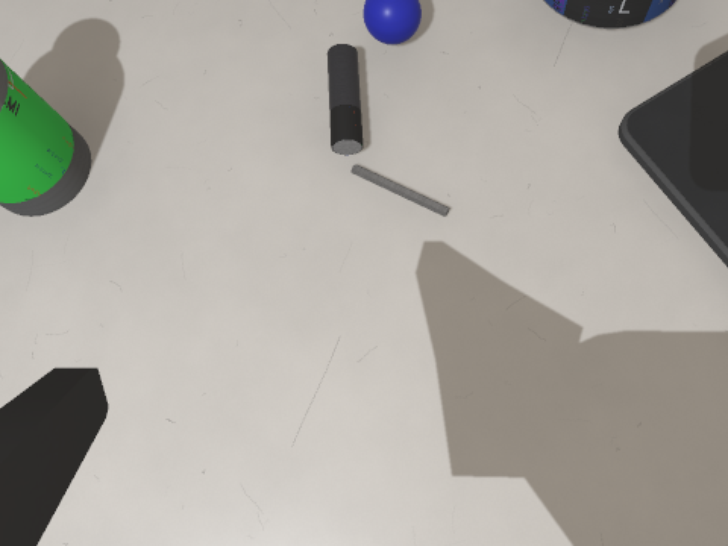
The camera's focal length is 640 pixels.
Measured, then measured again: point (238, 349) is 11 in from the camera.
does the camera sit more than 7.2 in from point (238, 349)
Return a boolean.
True
